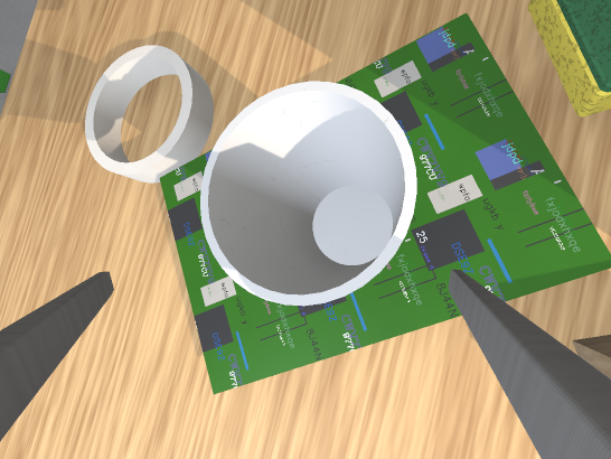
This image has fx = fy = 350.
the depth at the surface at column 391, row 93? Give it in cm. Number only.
18.4
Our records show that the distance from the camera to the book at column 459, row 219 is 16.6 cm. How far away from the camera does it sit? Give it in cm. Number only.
16.6
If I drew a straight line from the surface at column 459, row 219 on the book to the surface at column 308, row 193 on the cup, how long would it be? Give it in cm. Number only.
7.2
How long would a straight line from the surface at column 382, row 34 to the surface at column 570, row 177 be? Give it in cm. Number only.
12.8
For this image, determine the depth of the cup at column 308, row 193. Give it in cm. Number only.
17
